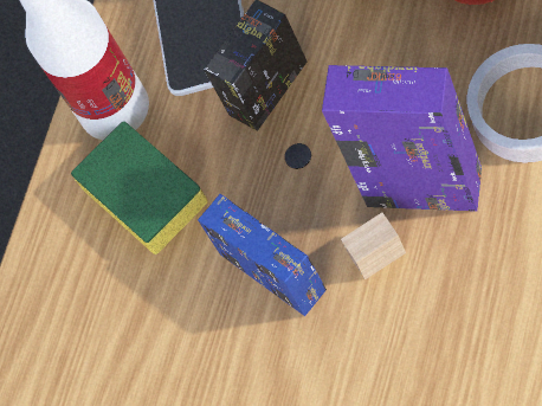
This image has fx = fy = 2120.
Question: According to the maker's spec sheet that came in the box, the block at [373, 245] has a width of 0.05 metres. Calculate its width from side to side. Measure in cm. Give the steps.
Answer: True size = 5.0 cm (from the question)
There's nothing to calculate: the width is 5.0 cm.
